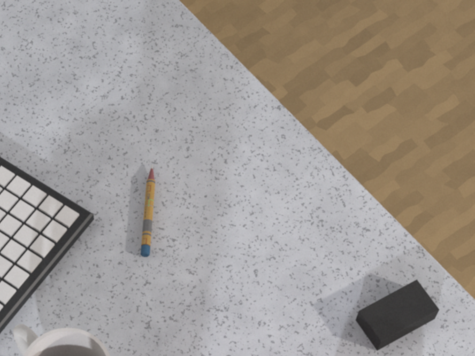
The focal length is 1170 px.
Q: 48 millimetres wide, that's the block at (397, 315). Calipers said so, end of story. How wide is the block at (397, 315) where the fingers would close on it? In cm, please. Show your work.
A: True size = 4.8 cm (from the question)
Answer: 4.8 cm
